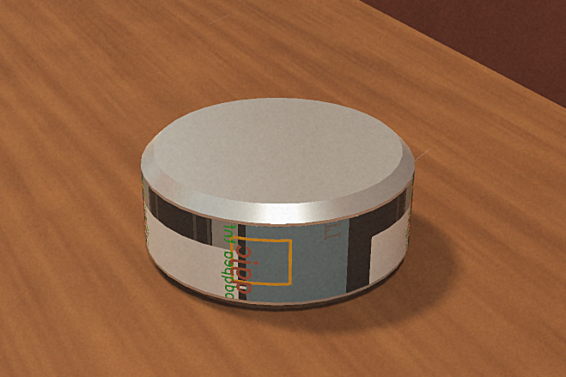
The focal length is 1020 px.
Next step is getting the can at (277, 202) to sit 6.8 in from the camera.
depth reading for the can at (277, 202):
11.1 in
